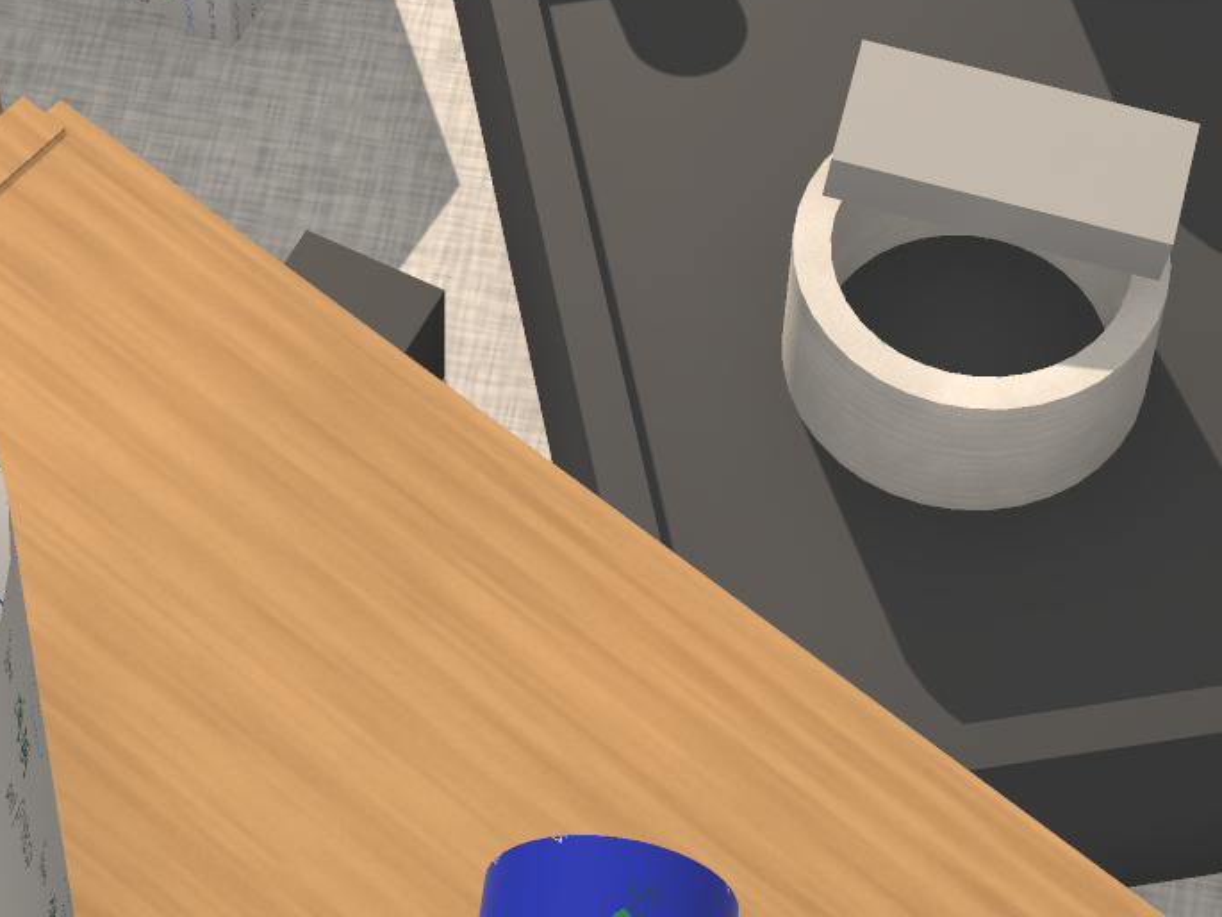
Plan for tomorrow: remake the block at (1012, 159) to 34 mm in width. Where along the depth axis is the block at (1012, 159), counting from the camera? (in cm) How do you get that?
Real size ≈ 4.0 cm
Edges: (993, 237), (1031, 83)
Size in pixels = √((1031 - 993)² + (237 - 83)²) = 159 px
Focal length ≈ 4630 px
Distance from the camera = focal length × real size / size in pixels = 4630 × 4.0 / 159 = 116.5 cm
